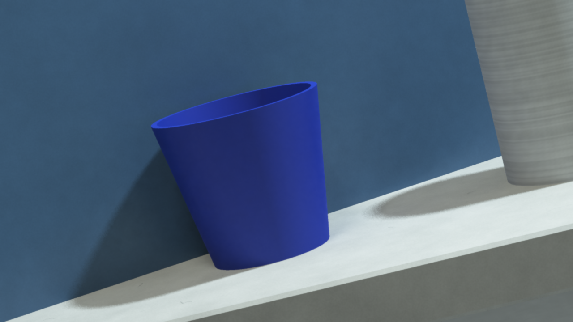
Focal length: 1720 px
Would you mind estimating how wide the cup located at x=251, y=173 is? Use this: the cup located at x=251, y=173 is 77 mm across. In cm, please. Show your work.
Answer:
Physical size ≈ 7.7 cm (given)
So the width is 7.7 cm.
